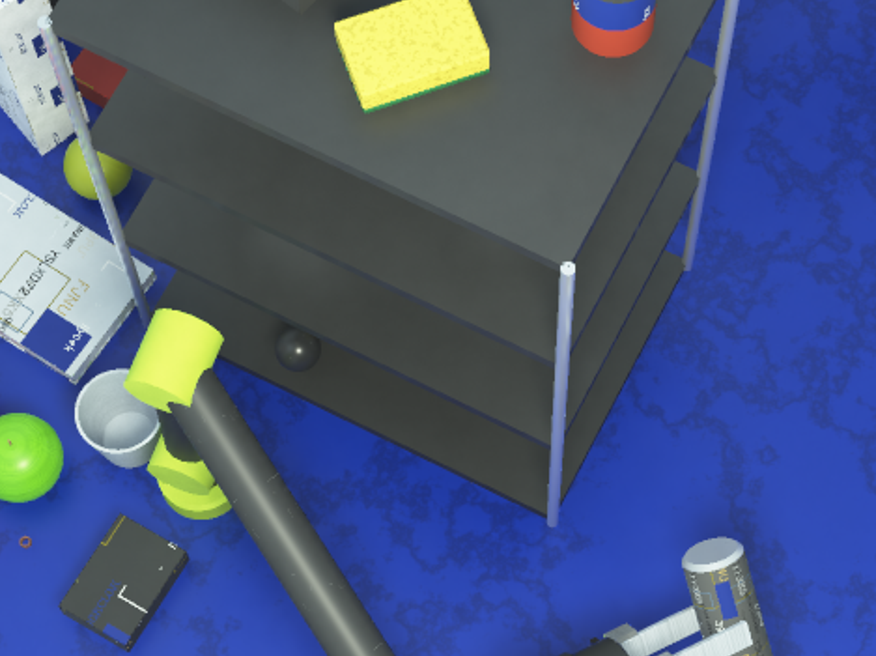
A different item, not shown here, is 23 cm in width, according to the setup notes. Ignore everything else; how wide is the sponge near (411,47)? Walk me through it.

Depth ≈ 185.0 cm
Endpoints: (398, 3), (427, 92)
Size in pixels = √((427 − 398)² + (92 − 3)²) = 94 px
Focal length ≈ 2620 px
True size = depth × size in pixels / focal length = 185.0 × 94 / 2620 = 6.6 cm
